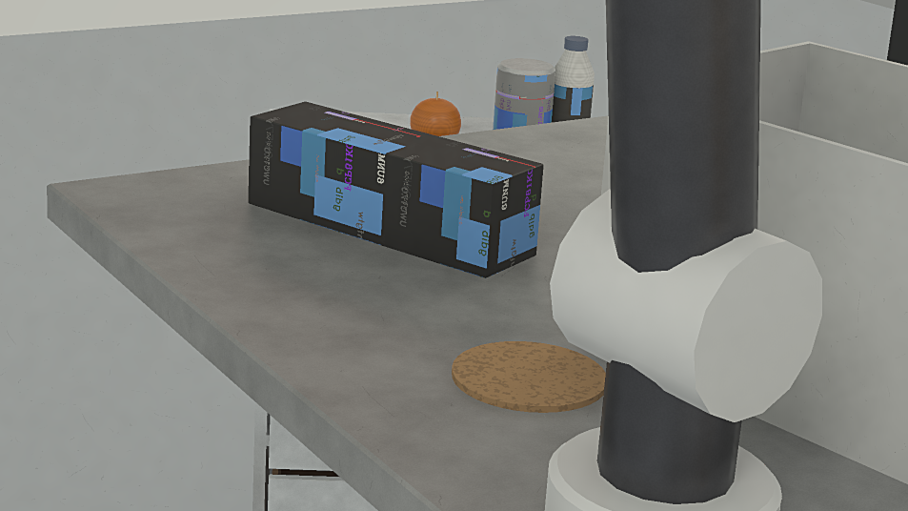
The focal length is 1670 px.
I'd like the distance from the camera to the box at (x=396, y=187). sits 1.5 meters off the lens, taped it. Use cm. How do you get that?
Distance: about 150.0 cm (given)
Answer: 150.0 cm
